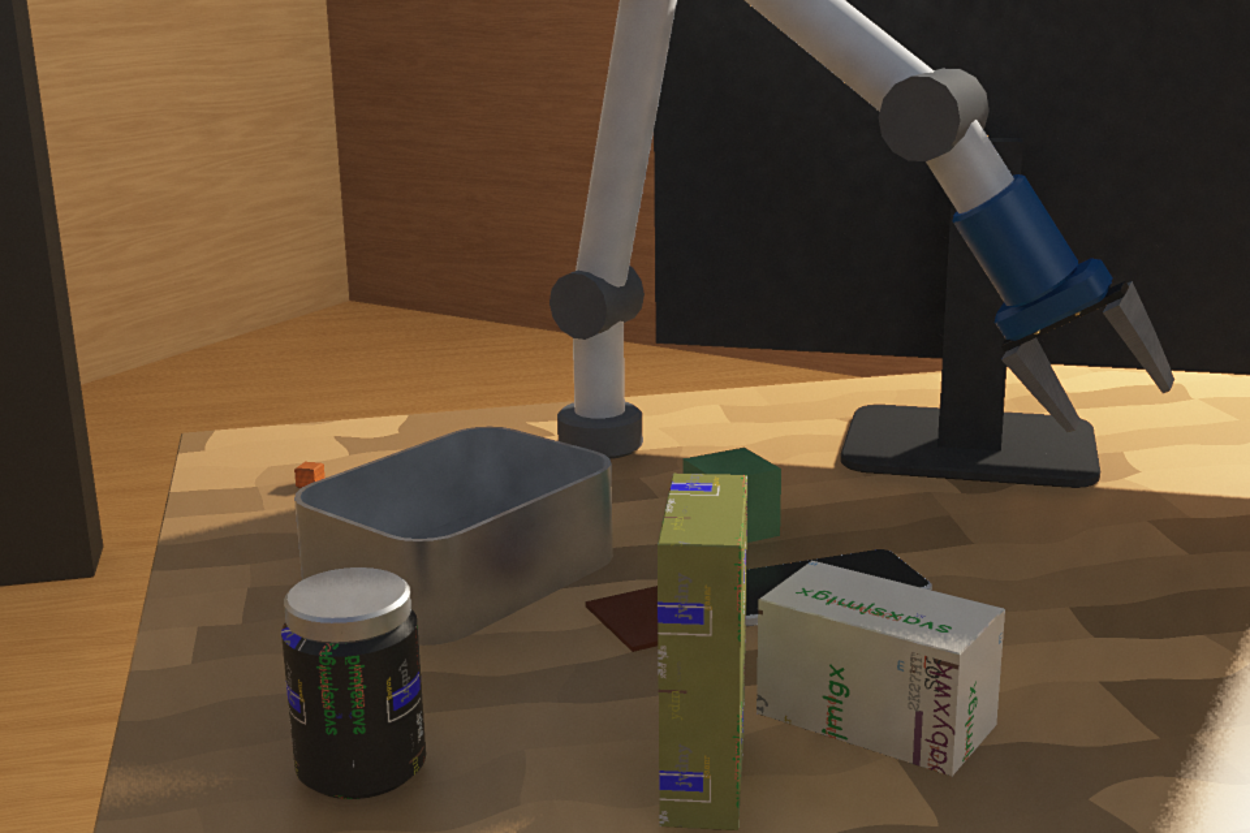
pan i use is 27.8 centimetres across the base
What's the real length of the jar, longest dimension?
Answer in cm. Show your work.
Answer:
Depth ≈ 79.3 cm
Edge pixels: (345, 569), (360, 798)
Size in the image = √((360 - 345)² + (798 - 569)²) = 229 px
Focal length ≈ 1450 px
Actual size = depth · size in the image / focal length = 79.3 · 229 / 1450 = 12.5 cm
